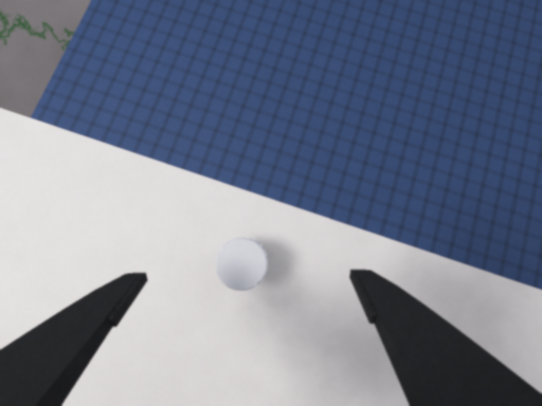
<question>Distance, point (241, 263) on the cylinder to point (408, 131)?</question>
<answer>0.16 m.</answer>
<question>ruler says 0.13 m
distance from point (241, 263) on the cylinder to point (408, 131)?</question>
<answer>0.13 m.</answer>
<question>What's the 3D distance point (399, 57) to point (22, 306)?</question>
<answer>0.27 m.</answer>
